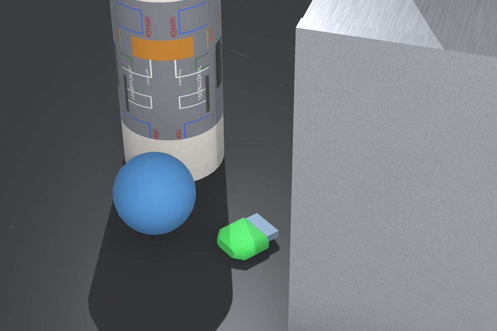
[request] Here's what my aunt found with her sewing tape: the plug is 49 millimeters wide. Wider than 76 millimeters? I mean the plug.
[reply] No
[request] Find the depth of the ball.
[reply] 879 millimeters
